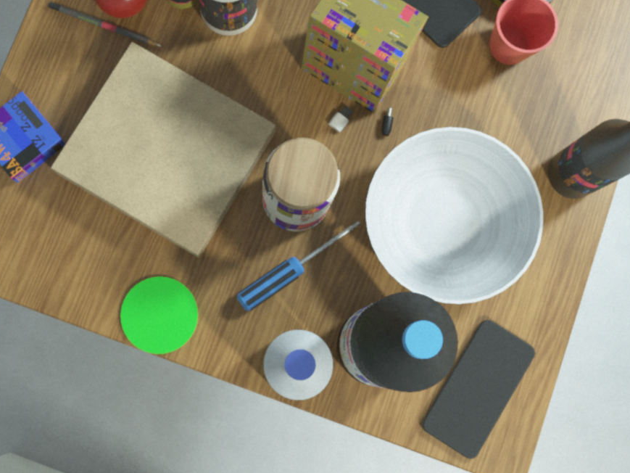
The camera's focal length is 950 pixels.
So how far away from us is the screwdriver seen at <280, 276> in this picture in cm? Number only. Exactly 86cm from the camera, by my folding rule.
86
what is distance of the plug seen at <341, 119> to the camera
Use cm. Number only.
90
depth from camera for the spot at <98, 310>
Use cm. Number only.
86
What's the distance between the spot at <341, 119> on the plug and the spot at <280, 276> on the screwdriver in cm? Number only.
16
